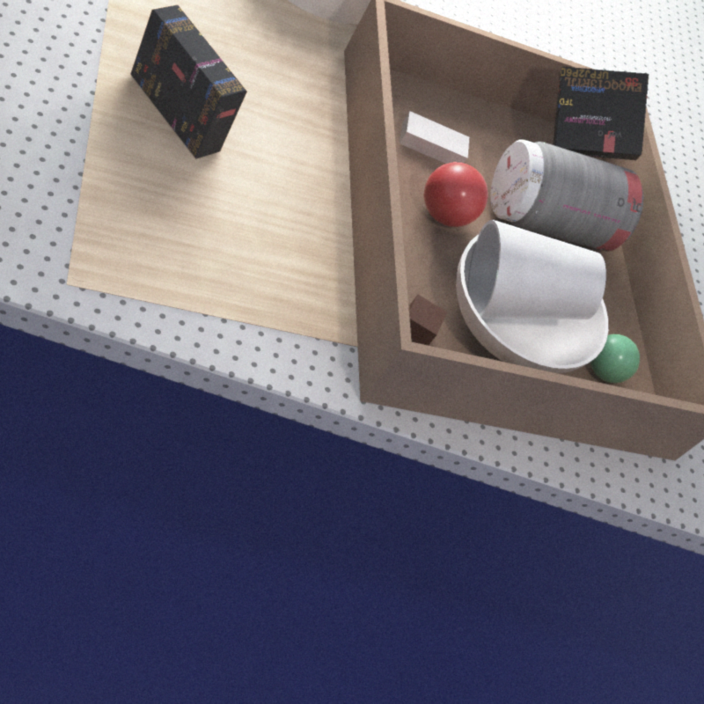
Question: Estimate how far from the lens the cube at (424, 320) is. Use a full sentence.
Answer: Measured from the camera, the cube at (424, 320) is 85.8 cm away.

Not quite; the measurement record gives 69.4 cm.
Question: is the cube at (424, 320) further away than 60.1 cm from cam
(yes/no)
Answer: Yes.

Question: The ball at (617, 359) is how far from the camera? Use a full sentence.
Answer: Seen from the camera, the ball at (617, 359) lies at a depth of 74.6 cm.

